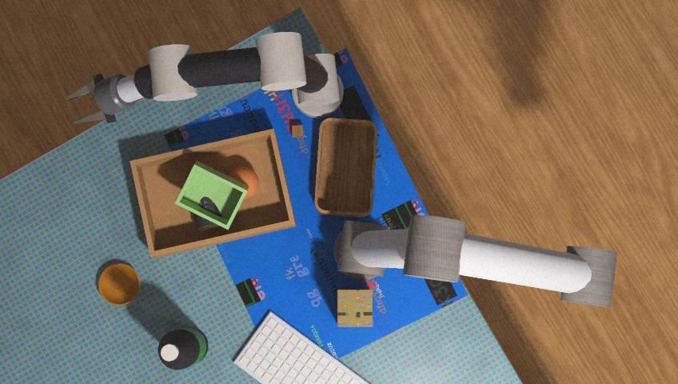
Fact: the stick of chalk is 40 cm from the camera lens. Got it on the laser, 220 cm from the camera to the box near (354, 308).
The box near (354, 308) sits 220 cm from the camera.
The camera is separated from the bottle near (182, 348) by 215 cm.
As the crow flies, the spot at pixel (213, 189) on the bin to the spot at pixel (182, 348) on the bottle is 35 cm.
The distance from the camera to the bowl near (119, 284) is 239 cm.
